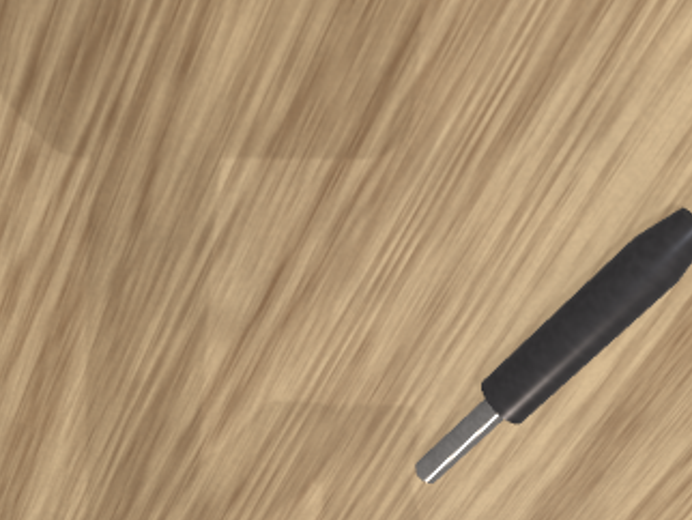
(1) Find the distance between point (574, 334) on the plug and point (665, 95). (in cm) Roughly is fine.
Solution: 3 cm
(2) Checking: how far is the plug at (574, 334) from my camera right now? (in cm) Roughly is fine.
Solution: 13 cm
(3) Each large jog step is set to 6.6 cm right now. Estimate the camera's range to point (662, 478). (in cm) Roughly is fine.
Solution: 15 cm
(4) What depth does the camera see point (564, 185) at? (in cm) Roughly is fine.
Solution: 13 cm
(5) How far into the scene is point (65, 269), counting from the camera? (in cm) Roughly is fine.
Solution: 14 cm
